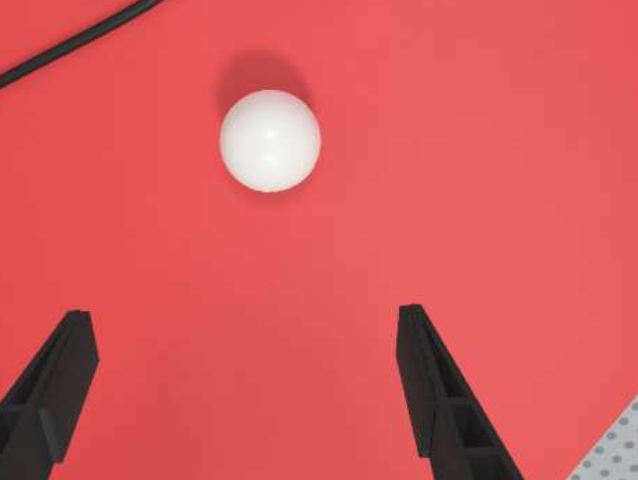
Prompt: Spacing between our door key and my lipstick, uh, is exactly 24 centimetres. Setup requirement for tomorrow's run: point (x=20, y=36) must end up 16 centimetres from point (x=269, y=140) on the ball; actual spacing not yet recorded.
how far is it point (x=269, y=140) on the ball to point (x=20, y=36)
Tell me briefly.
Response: roughly 12.5 centimetres

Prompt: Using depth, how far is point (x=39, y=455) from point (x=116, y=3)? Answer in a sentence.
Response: My estimate is 19.9 centimetres.

